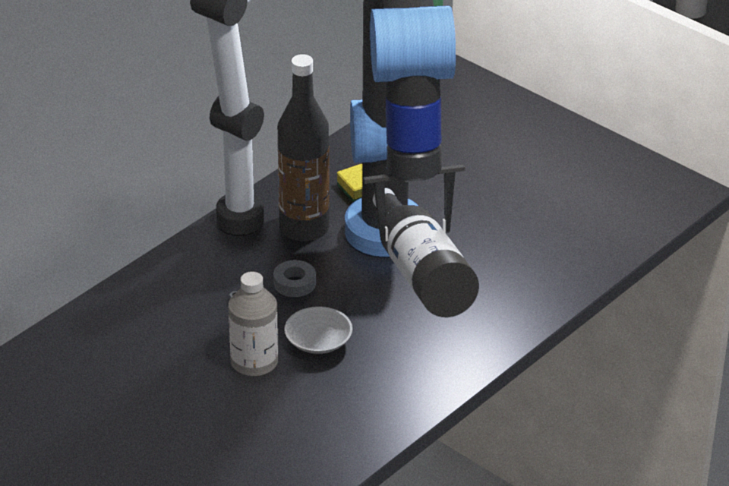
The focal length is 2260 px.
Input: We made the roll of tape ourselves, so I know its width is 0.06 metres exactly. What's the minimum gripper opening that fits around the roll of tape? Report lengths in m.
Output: 0.06 metres.
